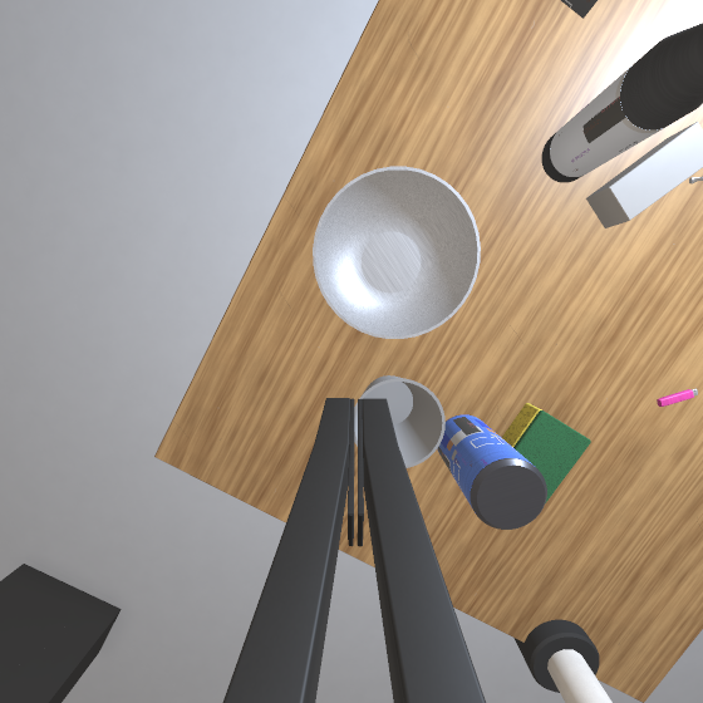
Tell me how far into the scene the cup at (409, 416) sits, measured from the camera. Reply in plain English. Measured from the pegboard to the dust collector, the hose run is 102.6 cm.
37.7 cm or so.
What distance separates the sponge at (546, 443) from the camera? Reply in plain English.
It's about 35.1 cm away.
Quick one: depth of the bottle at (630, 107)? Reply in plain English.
23.9 cm or so.
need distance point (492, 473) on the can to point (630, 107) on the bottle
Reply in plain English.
30.5 cm or so.
